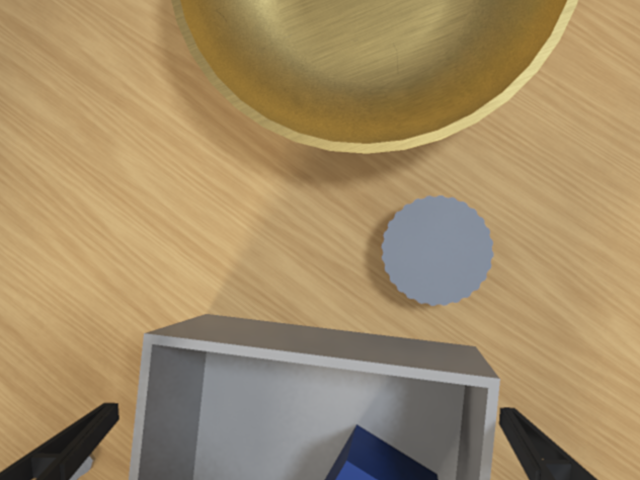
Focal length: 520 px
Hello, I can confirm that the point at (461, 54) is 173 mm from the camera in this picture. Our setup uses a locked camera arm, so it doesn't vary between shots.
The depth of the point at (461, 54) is 173 mm.
